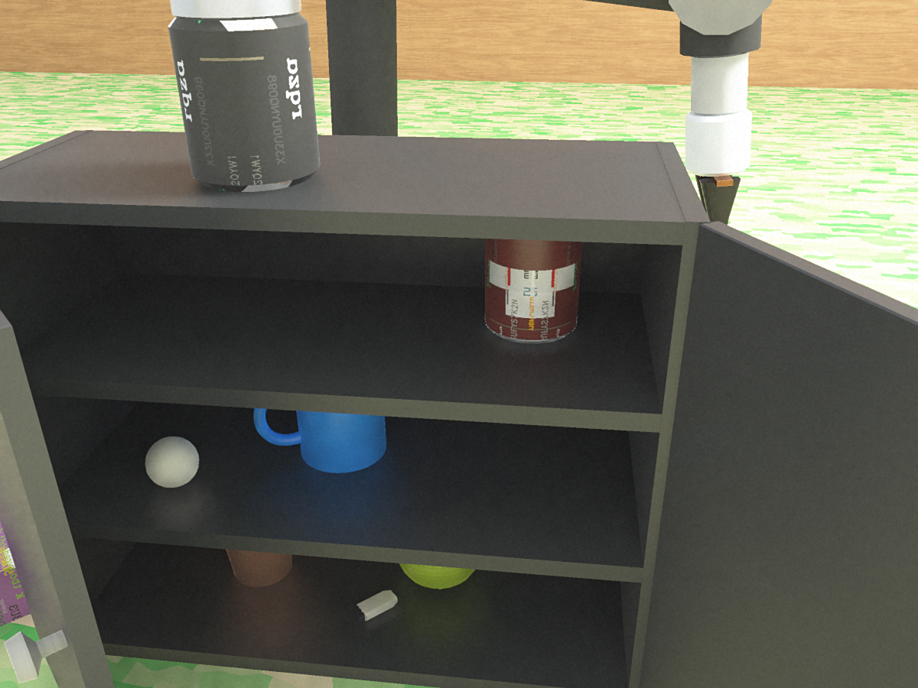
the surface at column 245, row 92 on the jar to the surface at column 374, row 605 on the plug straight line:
45.5 centimeters
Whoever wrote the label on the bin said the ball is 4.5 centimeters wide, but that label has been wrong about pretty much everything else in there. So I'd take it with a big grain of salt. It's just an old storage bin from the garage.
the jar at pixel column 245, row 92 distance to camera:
50.9 centimeters
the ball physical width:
4.1 centimeters
